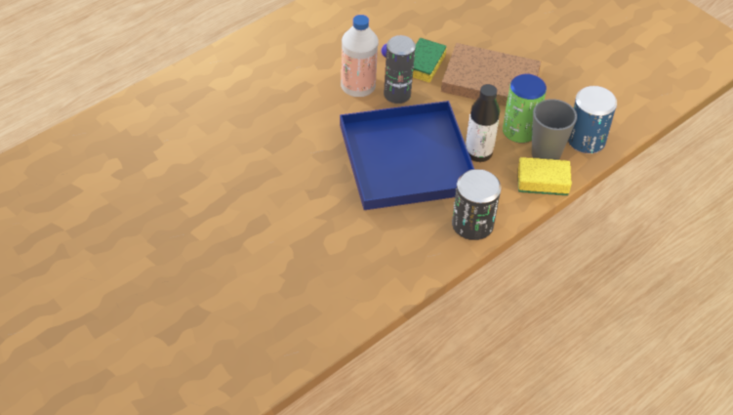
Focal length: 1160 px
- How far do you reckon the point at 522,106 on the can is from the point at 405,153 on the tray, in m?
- 0.23 m.
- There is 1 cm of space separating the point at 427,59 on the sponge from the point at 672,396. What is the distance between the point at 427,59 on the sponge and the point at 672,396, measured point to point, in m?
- That 1 cm doesn't fit this picture. I'd estimate 1 m.
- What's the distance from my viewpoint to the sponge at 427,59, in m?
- 2.27 m.
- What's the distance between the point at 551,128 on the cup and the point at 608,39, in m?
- 0.41 m.
